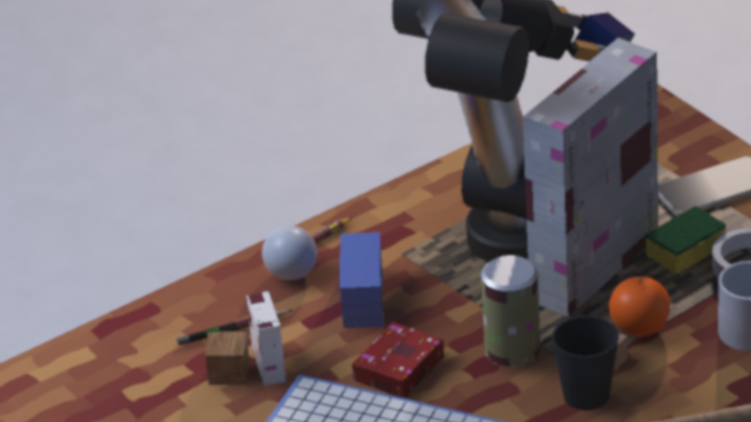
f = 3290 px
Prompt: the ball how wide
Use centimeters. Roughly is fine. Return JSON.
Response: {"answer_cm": 7}

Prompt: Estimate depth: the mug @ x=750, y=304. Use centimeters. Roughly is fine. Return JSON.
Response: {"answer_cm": 386}

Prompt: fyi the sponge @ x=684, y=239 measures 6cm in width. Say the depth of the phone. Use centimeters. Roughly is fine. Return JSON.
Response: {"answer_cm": 387}

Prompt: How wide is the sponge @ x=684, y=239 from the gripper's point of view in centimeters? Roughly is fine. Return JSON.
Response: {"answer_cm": 6}

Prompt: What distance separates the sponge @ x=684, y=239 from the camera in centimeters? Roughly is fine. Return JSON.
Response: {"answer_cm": 375}

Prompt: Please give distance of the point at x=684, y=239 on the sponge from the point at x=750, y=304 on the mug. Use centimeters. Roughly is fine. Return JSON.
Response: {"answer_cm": 18}

